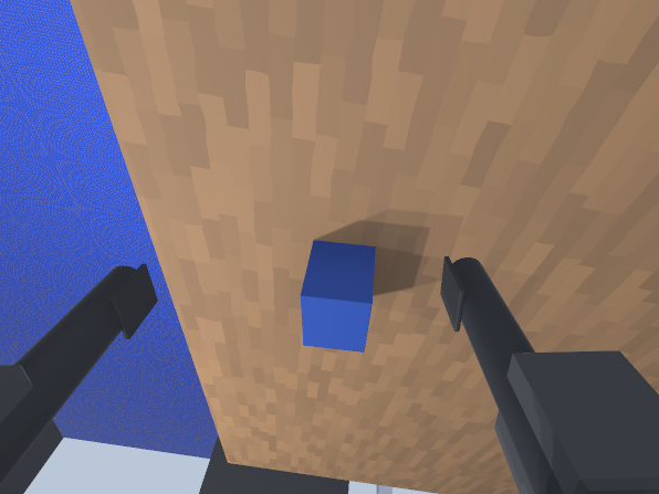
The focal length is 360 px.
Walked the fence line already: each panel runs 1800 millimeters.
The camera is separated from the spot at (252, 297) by 376 millimeters.
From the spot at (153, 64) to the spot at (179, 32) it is 28 millimeters.
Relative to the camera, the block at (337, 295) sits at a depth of 265 millimeters.
